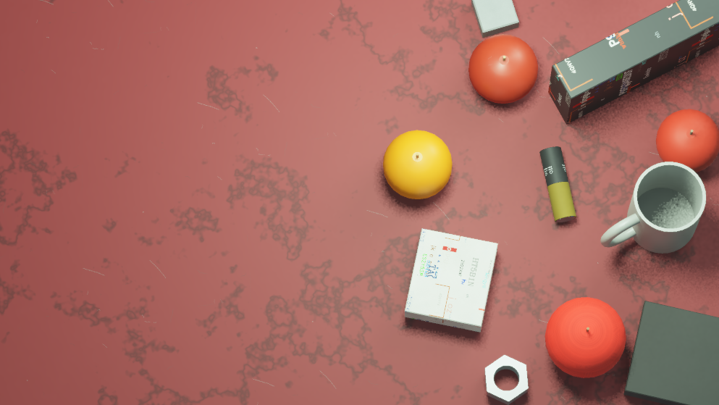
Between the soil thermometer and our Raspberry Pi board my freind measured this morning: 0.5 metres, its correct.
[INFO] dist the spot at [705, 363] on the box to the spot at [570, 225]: 0.2 metres.
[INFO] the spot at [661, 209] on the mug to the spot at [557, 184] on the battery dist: 0.1 metres.
